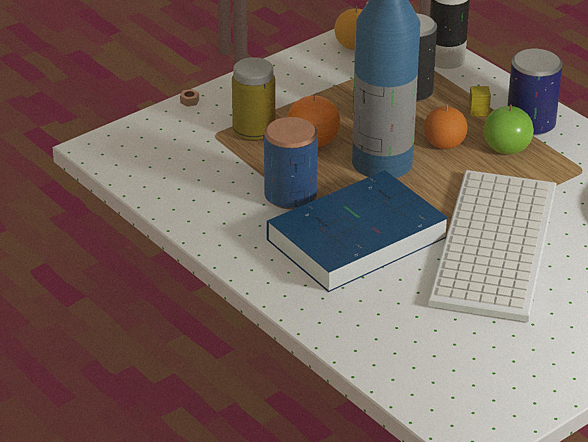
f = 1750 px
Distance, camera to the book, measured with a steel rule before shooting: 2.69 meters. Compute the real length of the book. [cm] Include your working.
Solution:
Distance from the camera ≈ 269.0 cm, as given
Edges: (290, 259), (426, 201)
Span in the image = √((426 - 290)² + (259 - 201)²) = 148 px
Physical span = distance from the camera × span in the image / focal length = 269.0 × 148 / 1750 = 22.7 cm
